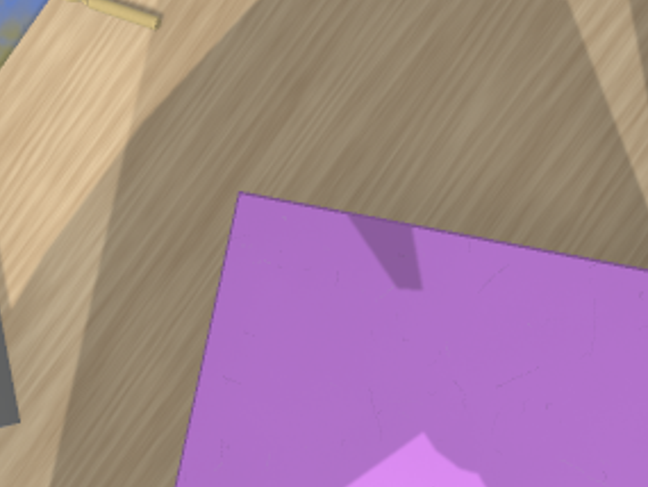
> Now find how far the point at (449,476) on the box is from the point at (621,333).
Somewhere around 4.9 centimeters.
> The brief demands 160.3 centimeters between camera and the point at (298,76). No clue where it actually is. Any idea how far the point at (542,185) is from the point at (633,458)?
They're about 10.9 centimeters apart.
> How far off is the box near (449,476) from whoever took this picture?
I'd say 17.5 centimeters.
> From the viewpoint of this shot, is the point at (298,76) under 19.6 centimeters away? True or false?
false
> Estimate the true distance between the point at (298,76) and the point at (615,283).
roughly 14 centimeters
